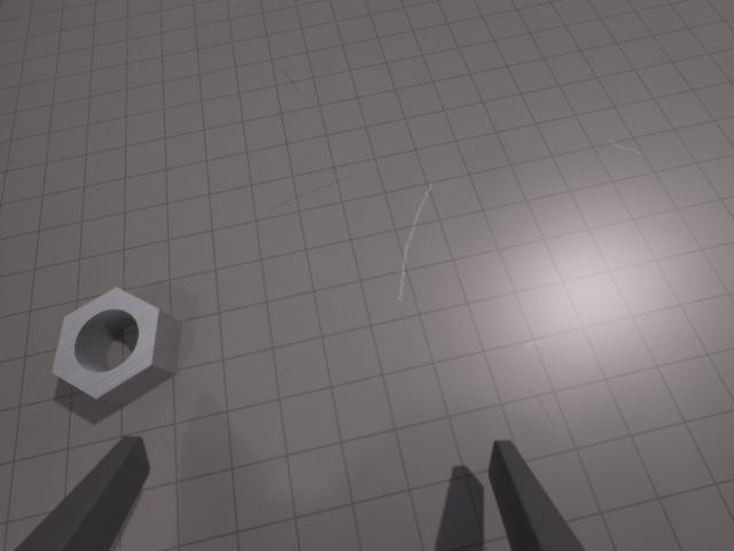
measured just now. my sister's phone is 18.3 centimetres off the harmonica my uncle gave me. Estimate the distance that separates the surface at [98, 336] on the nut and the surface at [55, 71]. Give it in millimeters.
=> 154
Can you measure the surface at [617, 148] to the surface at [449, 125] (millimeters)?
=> 70
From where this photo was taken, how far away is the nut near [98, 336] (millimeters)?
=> 146
